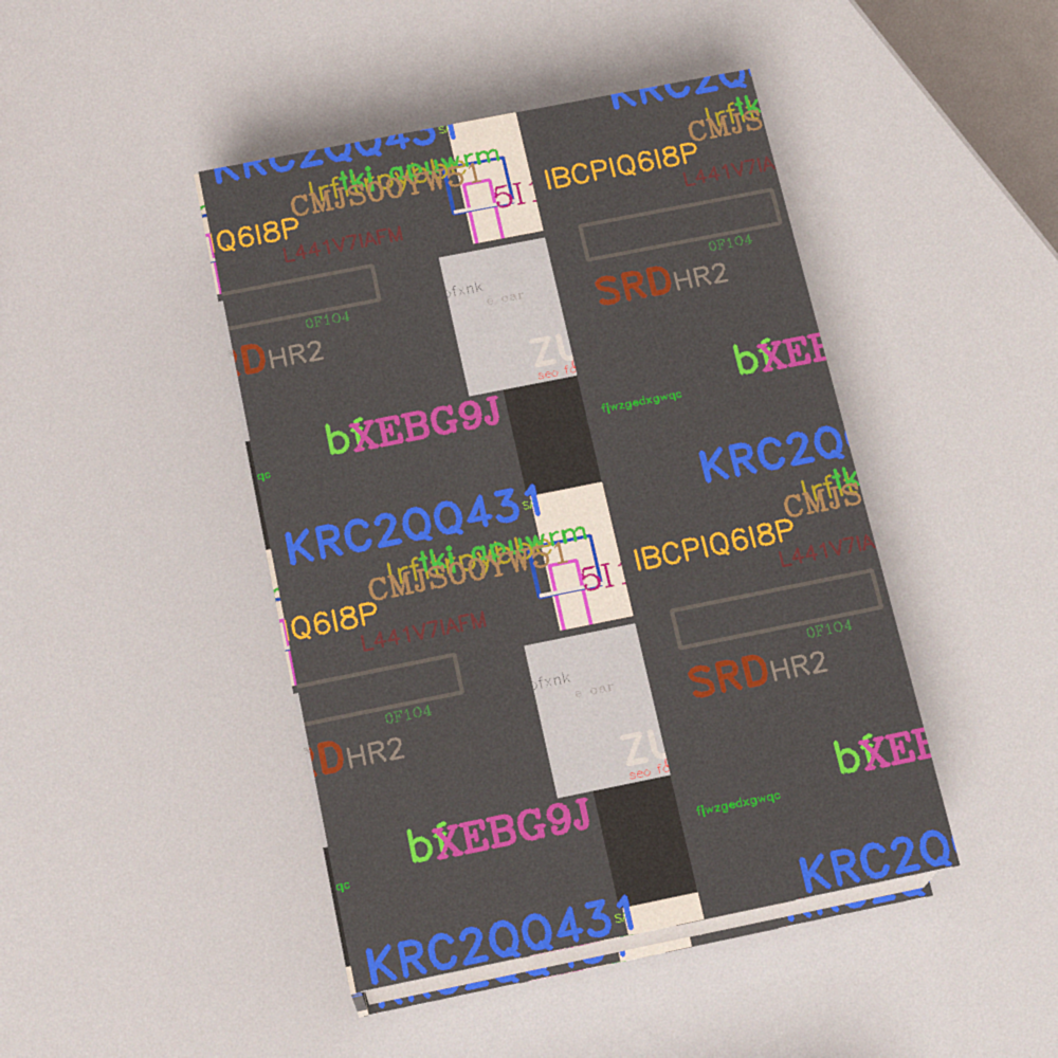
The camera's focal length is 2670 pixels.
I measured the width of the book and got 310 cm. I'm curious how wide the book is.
Roughly 11.8 cm. The 310 cm figure must have the wrong number or unit.

